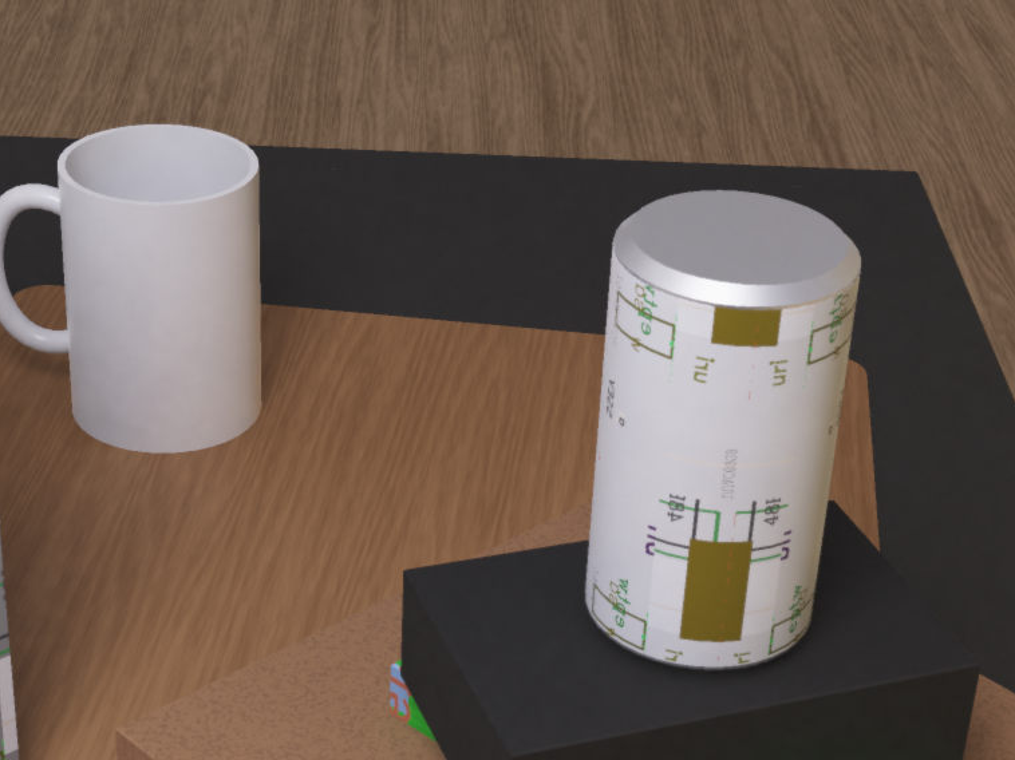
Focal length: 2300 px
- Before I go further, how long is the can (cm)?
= 13.3
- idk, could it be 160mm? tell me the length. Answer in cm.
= 13.3
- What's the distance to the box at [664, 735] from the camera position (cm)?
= 62.9
